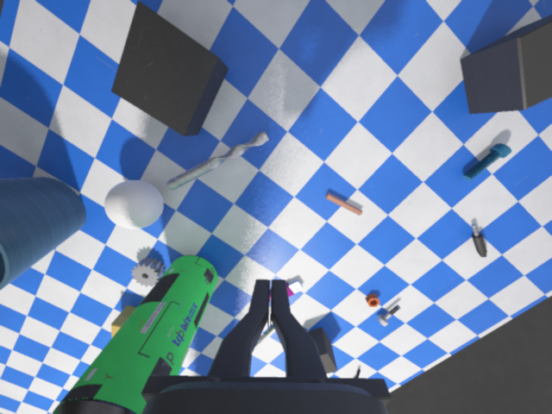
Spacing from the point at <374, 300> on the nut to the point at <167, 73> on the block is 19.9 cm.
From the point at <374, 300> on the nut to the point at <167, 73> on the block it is 19.9 cm.
